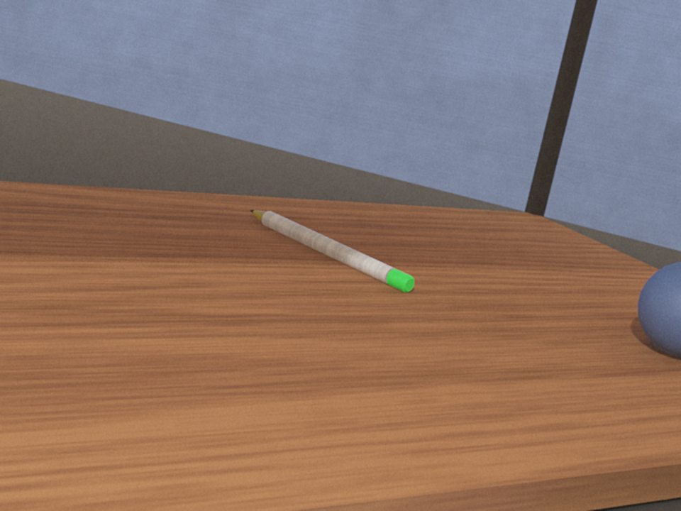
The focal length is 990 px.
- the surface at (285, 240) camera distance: 47.4 centimeters.
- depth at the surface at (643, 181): 270.1 centimeters.
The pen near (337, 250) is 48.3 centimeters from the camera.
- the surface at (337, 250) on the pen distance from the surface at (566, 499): 20.5 centimeters.
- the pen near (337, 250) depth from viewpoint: 48.3 centimeters.
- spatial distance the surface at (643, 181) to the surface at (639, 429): 266.1 centimeters.
